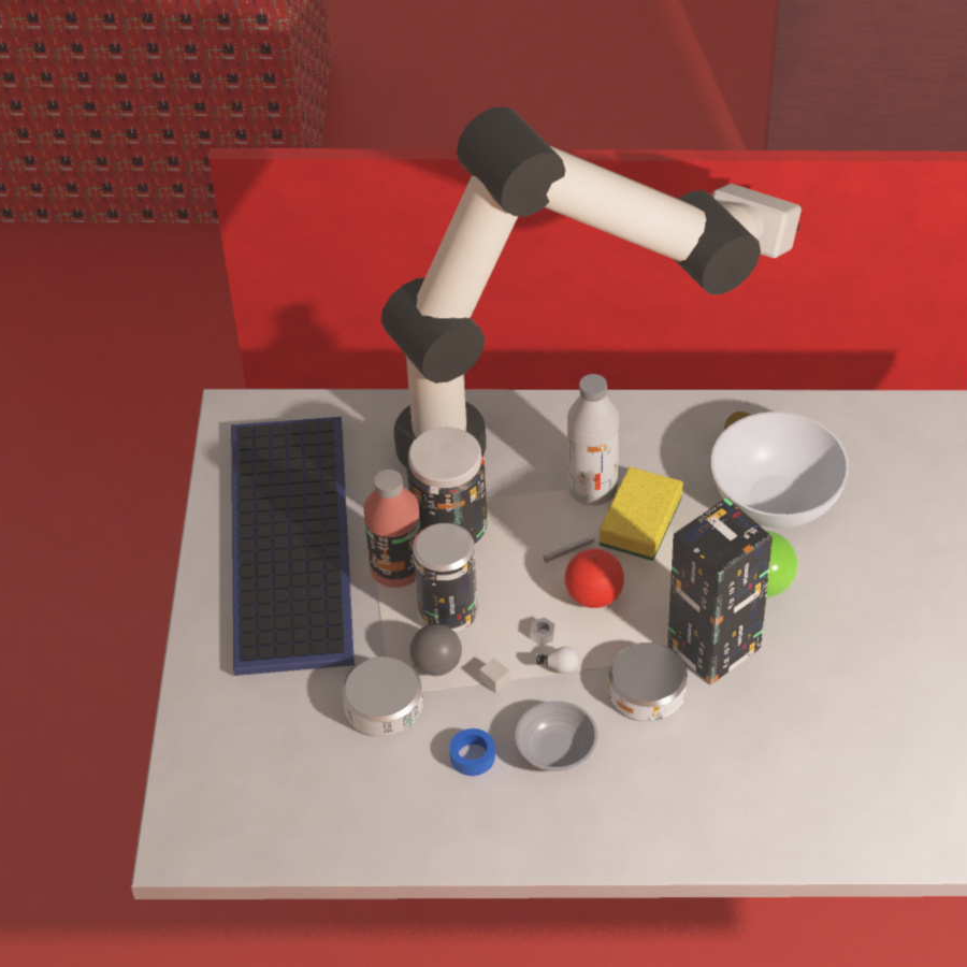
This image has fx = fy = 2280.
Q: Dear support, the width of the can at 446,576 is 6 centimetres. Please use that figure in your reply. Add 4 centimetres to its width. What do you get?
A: 10 centimetres
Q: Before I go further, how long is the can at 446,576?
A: 11 centimetres
